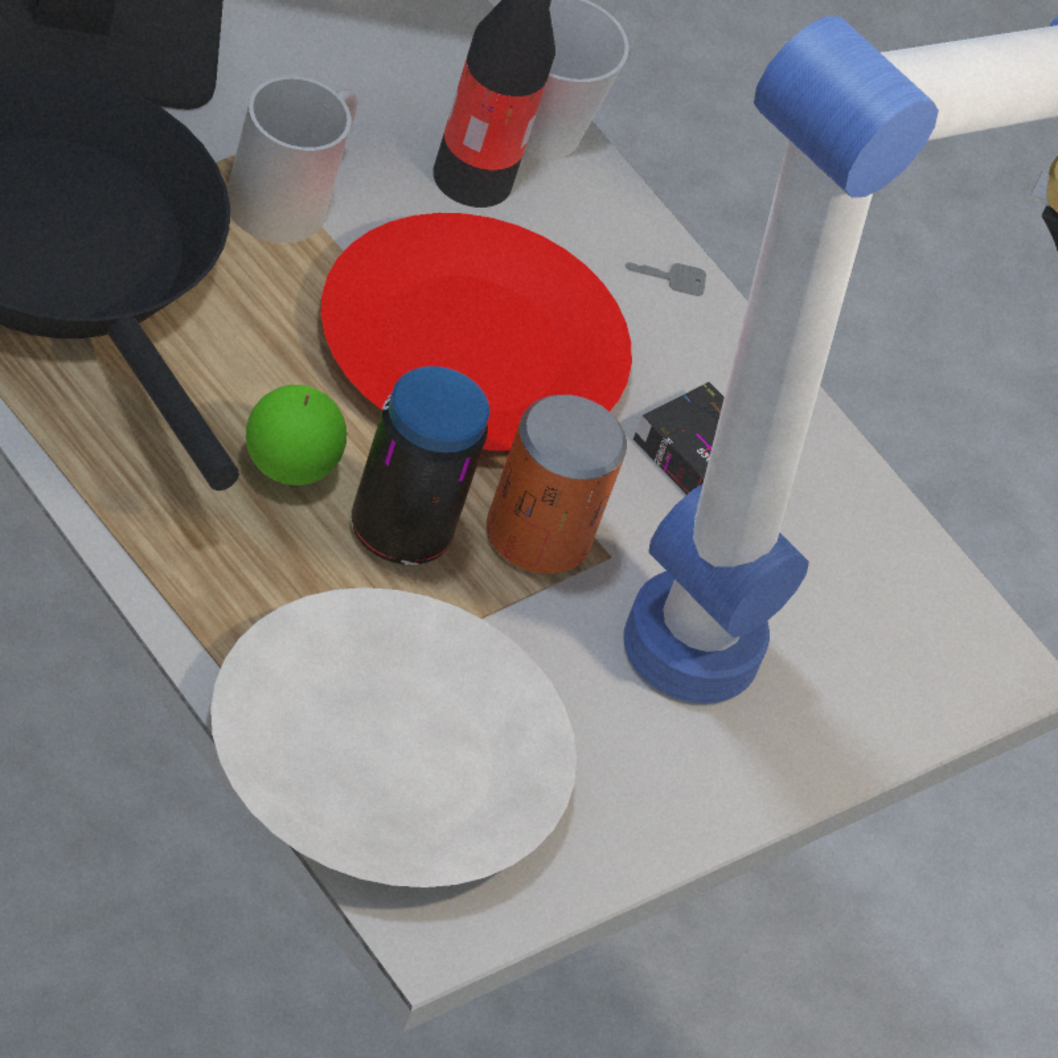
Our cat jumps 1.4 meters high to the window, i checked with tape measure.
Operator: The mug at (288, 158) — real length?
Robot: 0.12 meters
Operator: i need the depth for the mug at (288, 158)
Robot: 3.17 meters
